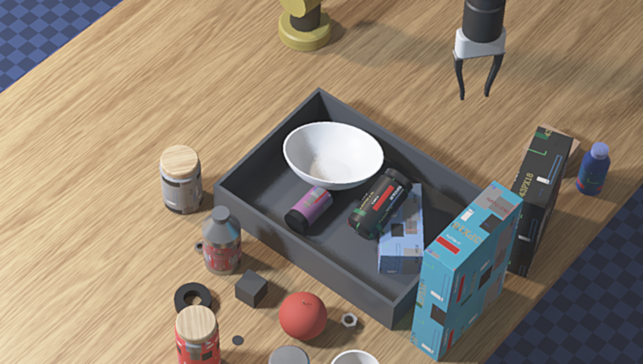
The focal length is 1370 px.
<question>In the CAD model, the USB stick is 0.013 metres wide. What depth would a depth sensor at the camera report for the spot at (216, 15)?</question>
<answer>~2.77 metres</answer>
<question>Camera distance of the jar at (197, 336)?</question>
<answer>~2.15 metres</answer>
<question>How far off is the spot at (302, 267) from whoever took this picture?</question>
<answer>~2.4 metres</answer>
